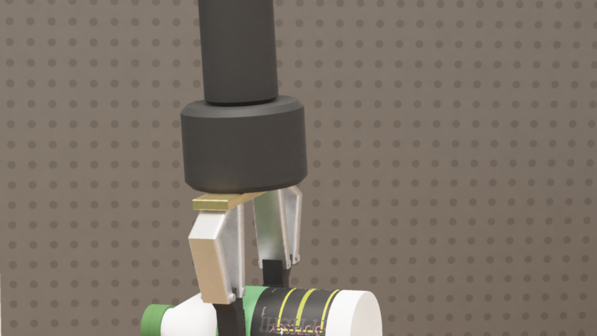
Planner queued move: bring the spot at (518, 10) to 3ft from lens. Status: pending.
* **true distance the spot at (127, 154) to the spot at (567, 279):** 3ft
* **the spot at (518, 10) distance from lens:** 12ft
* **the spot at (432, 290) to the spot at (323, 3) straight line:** 2ft
